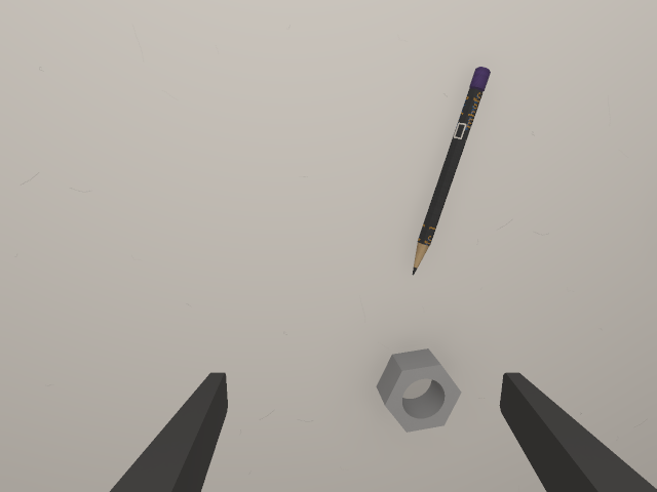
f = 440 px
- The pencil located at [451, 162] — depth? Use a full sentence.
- Seen from the camera, the pencil located at [451, 162] lies at a depth of 23.2 cm.
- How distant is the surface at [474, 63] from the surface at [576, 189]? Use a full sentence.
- The segment joining the surface at [576, 189] and the surface at [474, 63] has a length of 9.4 cm.
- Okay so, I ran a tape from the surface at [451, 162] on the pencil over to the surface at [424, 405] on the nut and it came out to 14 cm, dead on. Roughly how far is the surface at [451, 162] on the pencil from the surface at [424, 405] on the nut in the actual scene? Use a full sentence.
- The distance from the surface at [451, 162] on the pencil to the surface at [424, 405] on the nut is 14 cm.
